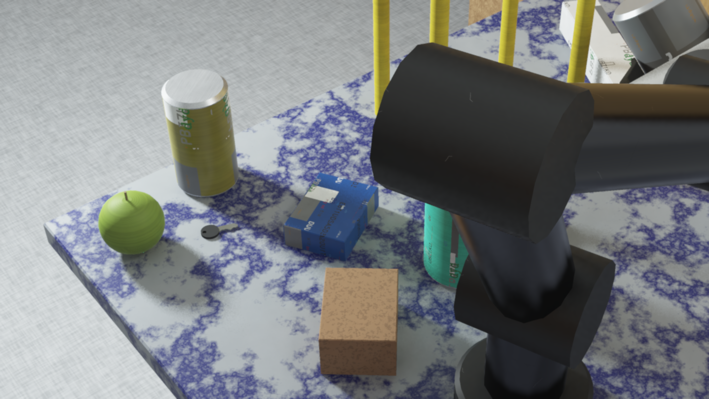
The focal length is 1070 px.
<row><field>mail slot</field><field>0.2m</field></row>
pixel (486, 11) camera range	2.39m.
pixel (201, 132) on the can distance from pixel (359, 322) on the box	0.27m.
